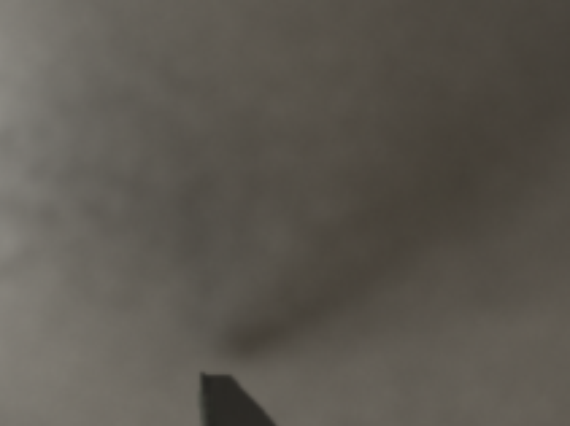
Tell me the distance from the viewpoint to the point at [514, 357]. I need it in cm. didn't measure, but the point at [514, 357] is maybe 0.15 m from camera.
17
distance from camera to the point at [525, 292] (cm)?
16.2
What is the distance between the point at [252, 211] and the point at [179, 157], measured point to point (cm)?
2
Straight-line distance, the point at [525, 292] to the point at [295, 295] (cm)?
6.2
